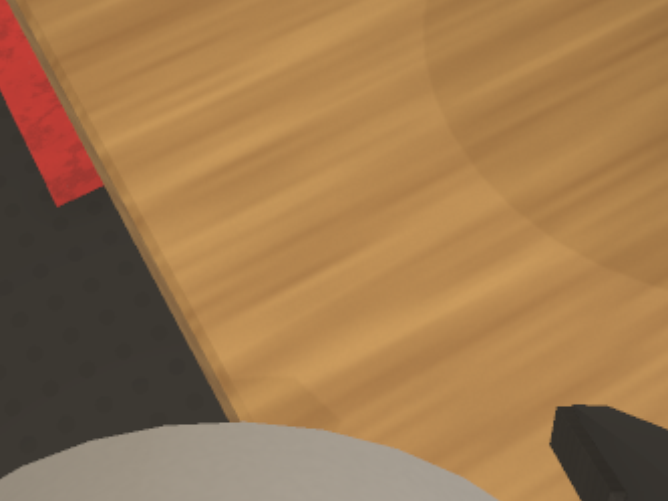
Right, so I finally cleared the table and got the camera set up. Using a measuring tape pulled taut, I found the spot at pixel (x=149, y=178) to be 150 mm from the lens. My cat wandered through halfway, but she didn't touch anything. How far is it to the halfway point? 75 mm
